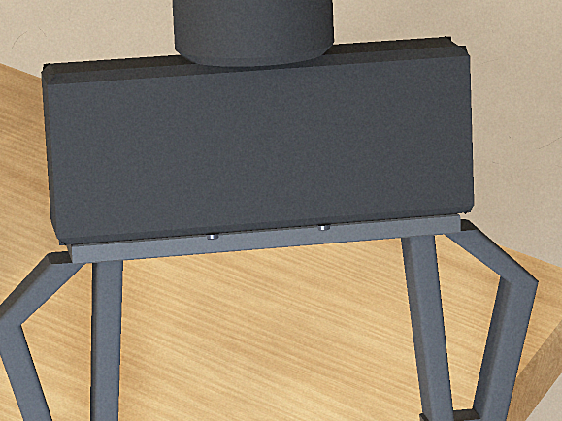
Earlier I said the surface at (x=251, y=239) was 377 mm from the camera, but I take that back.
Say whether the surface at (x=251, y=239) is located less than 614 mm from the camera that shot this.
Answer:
nope
